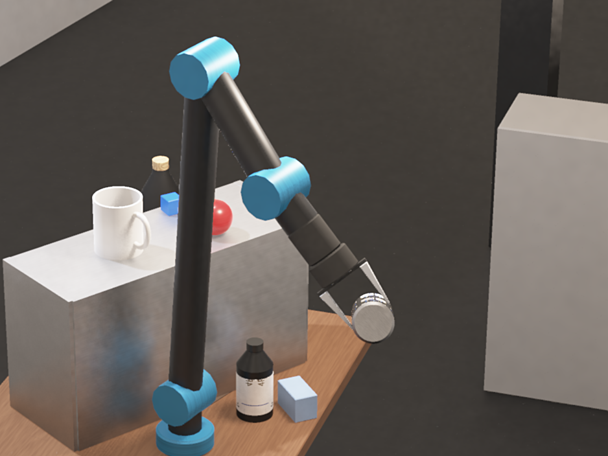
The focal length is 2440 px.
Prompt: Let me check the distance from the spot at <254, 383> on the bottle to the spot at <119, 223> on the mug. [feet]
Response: about 1.2 ft

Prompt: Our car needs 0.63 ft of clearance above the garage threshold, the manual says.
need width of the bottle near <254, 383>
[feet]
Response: about 0.2 ft

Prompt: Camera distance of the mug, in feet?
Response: about 13.6 ft

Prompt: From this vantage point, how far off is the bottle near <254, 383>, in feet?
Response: about 13.9 ft

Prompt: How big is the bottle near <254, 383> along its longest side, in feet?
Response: about 0.5 ft

